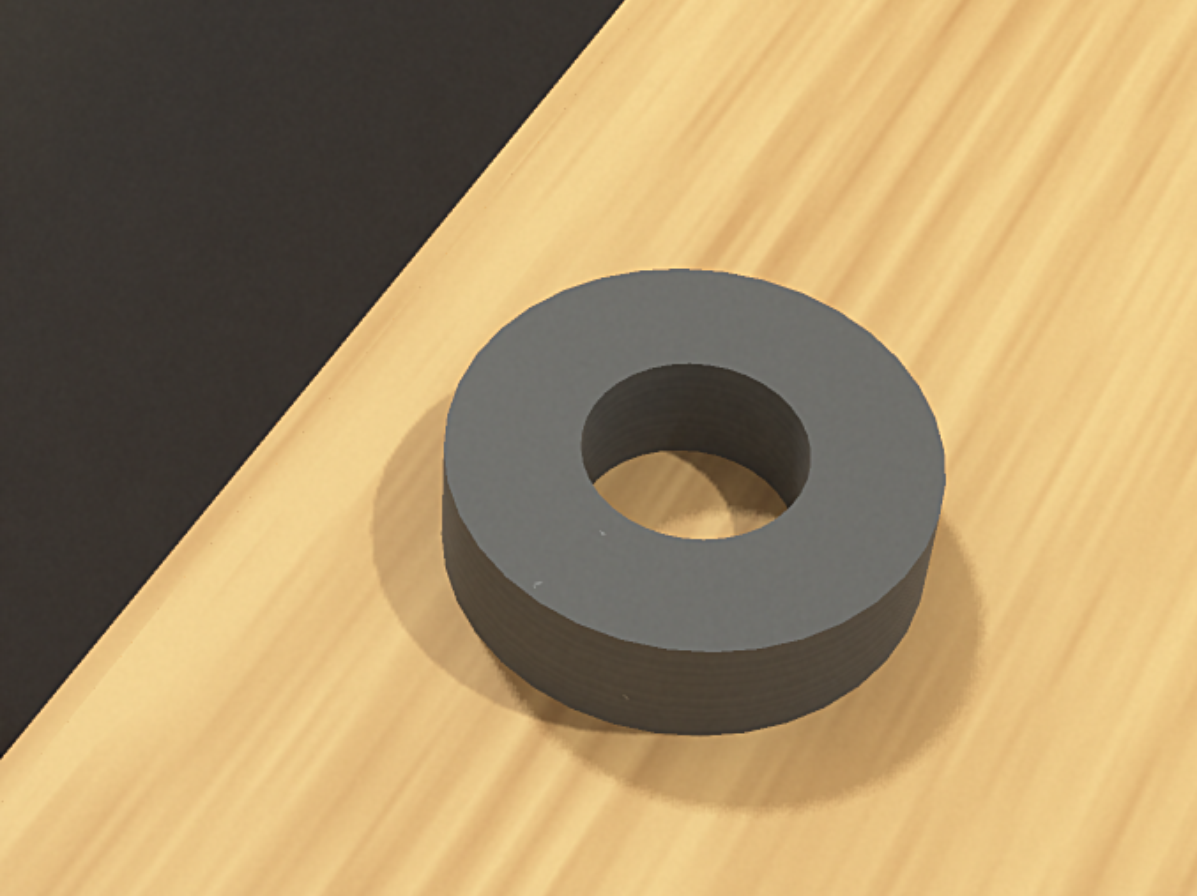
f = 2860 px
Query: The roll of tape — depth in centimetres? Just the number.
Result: 37.8
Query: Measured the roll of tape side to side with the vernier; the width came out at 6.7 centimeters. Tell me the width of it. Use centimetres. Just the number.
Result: 6.7
